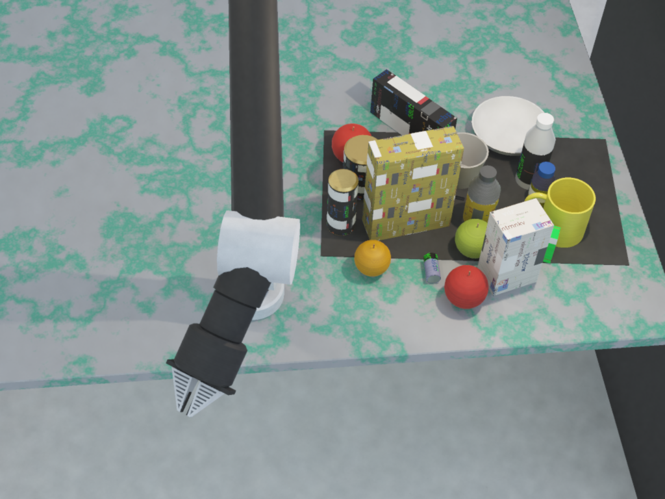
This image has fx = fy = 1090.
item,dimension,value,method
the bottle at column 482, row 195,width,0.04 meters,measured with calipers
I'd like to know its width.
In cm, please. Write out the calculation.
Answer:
Real size ≈ 4.0 cm, as given
Answer: 4.0 cm
